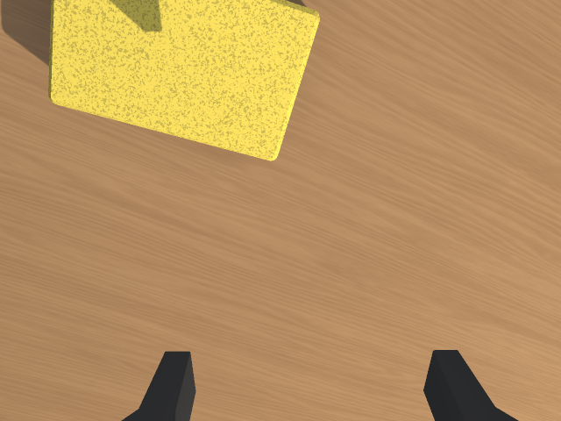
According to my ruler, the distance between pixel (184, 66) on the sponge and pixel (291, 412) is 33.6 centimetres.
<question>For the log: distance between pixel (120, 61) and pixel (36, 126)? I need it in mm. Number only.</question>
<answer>91</answer>
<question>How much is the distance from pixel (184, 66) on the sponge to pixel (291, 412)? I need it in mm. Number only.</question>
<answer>336</answer>
